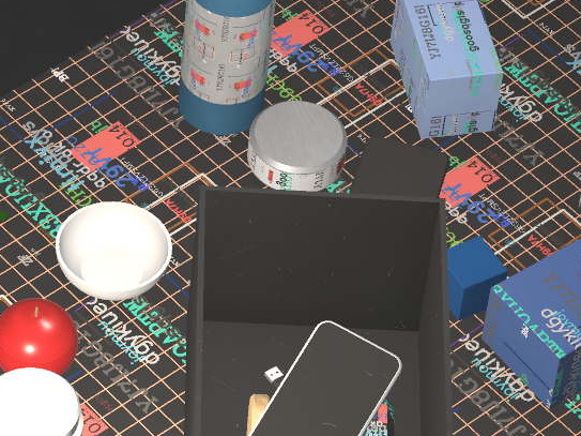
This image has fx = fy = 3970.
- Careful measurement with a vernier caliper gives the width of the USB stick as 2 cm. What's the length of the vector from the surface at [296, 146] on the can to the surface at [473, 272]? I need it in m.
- 0.2 m
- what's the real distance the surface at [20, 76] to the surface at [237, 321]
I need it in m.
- 1.07 m
